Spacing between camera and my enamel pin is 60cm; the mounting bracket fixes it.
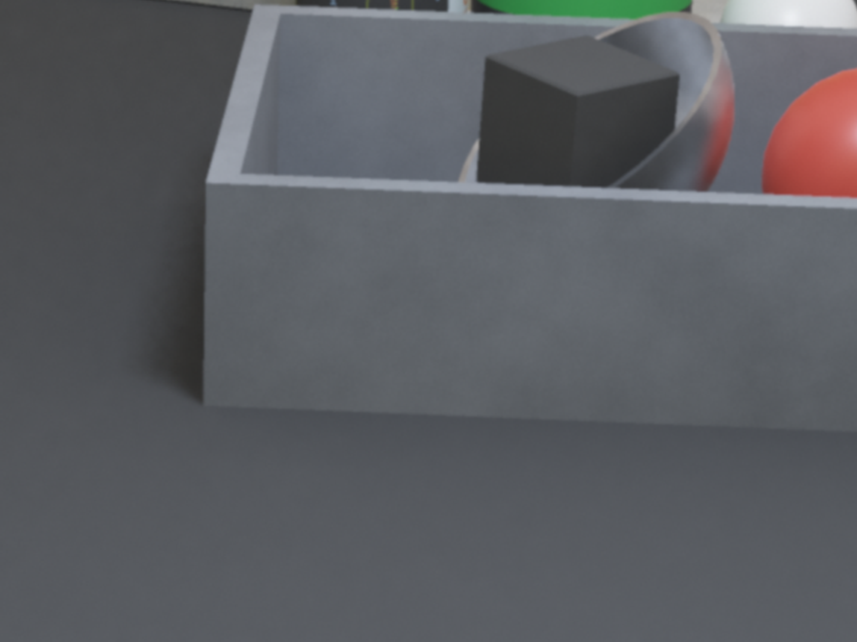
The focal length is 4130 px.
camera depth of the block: 132cm.
